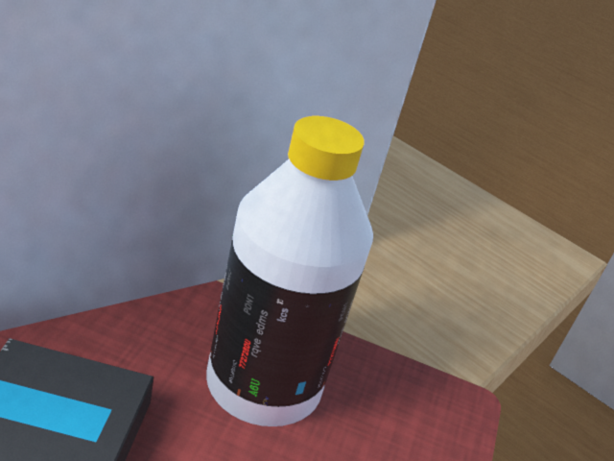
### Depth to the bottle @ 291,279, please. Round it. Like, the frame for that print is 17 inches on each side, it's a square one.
approximately 13 inches

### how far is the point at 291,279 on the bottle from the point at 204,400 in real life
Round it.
approximately 4 inches

